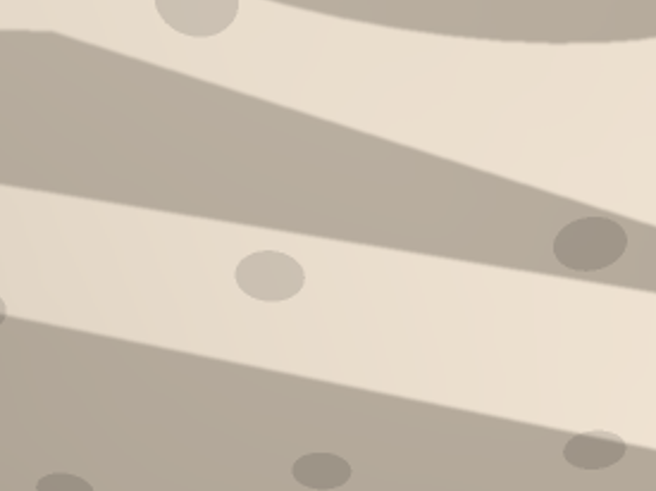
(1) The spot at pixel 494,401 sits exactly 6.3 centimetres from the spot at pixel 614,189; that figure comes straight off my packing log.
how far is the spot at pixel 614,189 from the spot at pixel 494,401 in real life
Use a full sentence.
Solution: Measured point to point, the spot at pixel 494,401 and the spot at pixel 614,189 are 6.3 centimetres apart.
